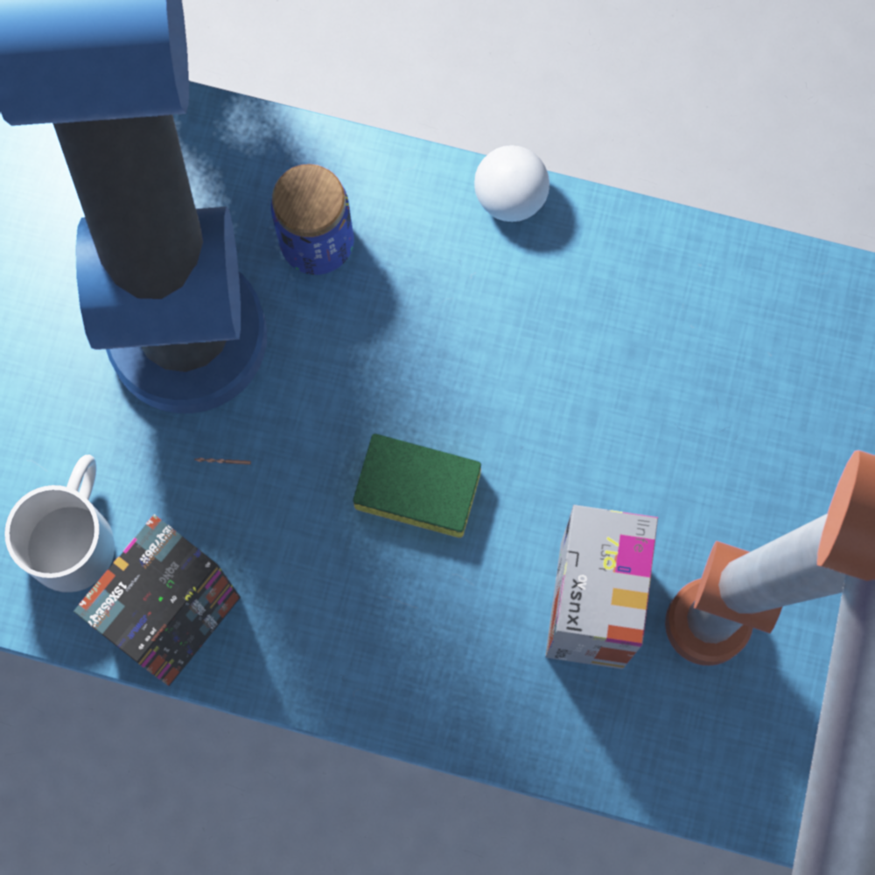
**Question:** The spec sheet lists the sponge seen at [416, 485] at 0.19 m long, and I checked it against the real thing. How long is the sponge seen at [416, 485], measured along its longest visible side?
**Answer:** 0.19 m

